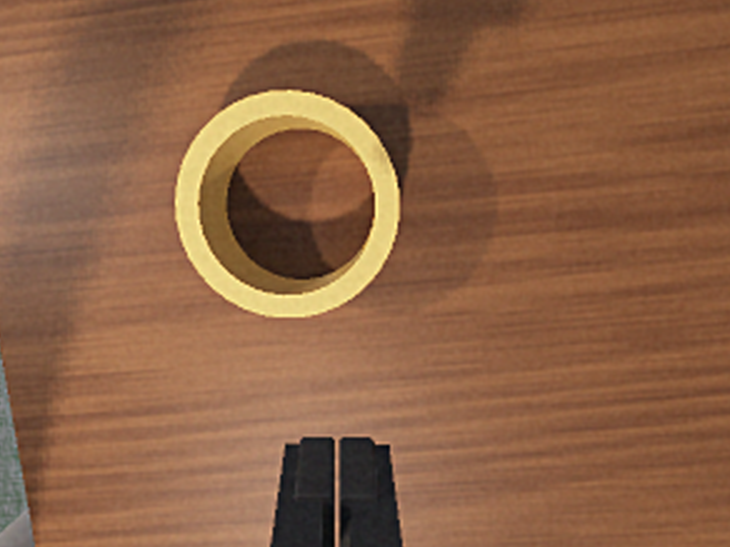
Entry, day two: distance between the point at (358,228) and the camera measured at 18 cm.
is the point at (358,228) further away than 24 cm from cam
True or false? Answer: false
